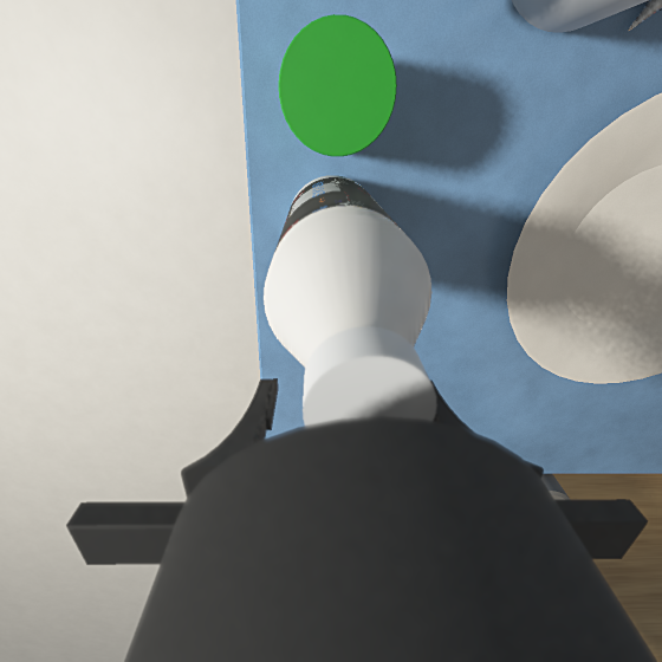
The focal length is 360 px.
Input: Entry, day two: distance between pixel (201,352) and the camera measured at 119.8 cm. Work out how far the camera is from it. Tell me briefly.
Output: 119.8 cm.
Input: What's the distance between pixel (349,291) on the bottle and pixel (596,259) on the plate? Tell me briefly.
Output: Straight line: 29.9 cm.
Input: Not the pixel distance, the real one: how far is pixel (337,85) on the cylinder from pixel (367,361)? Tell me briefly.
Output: Straight line: 16 cm.
